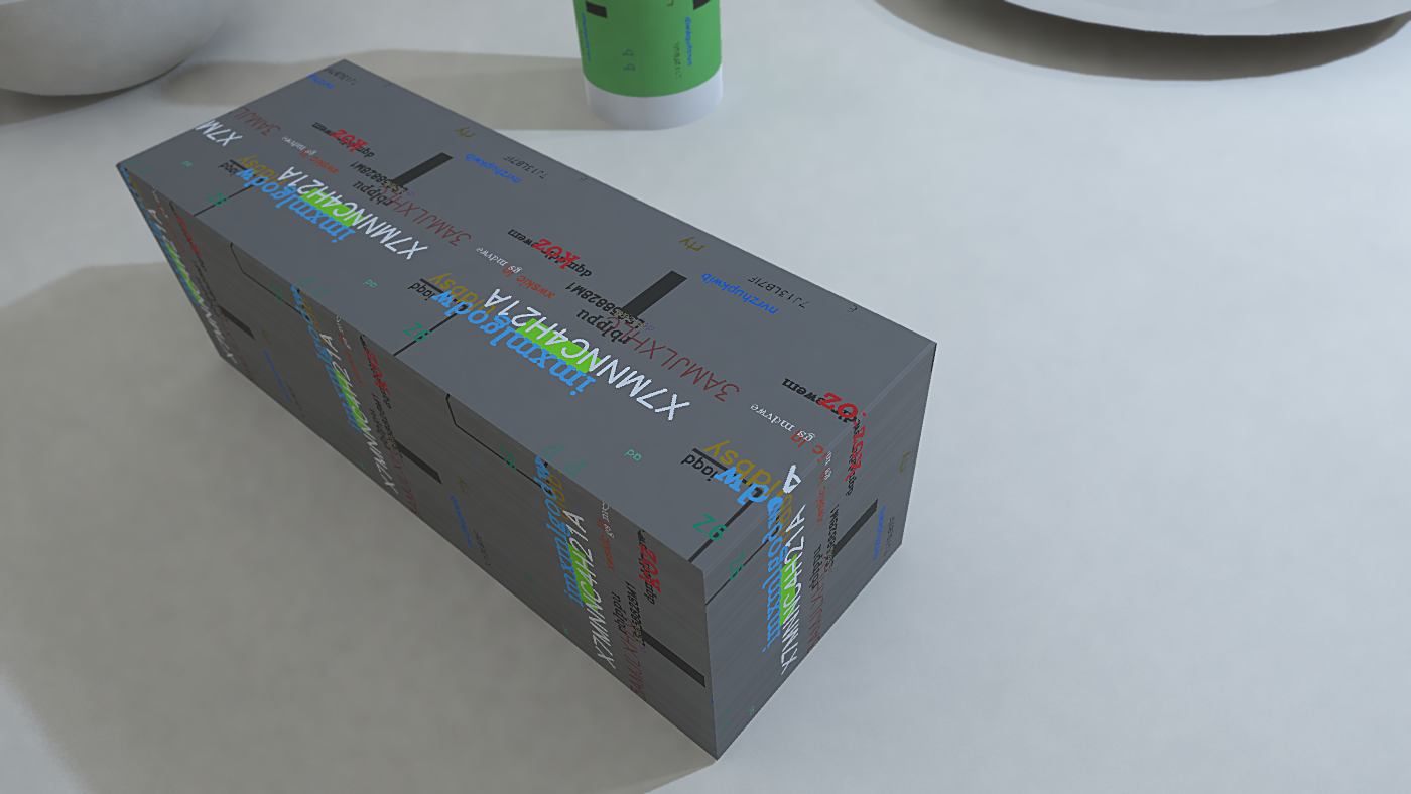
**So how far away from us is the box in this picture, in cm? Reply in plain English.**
Relative to the camera, the box sits at a depth of 19.5 cm.

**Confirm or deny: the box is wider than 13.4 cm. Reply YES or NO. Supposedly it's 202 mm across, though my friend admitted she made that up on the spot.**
NO

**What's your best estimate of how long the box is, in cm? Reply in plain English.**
The longest visible dimension of the box is 21.7 cm.

